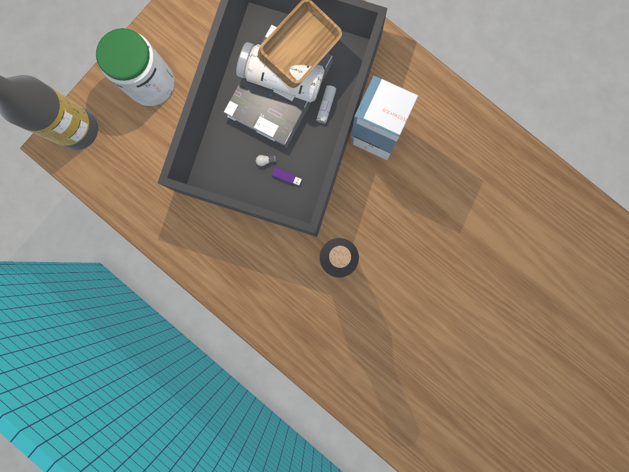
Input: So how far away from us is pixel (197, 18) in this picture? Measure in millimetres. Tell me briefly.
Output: It's about 1068 millimetres away.
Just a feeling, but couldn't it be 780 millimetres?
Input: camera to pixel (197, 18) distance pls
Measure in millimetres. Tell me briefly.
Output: Maybe 1068 millimetres.
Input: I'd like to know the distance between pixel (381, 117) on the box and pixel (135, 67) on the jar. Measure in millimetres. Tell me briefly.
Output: Roughly 387 millimetres in a straight line.
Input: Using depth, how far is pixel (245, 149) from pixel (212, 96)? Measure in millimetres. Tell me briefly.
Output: Around 108 millimetres.
